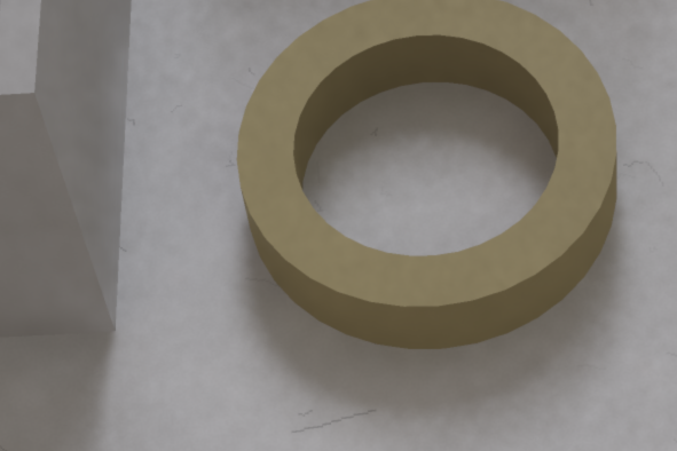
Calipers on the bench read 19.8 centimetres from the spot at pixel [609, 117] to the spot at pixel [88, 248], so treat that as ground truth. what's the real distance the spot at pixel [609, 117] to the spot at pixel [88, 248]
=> 19.8 centimetres
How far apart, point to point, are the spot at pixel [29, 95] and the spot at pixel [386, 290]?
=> around 16.2 centimetres
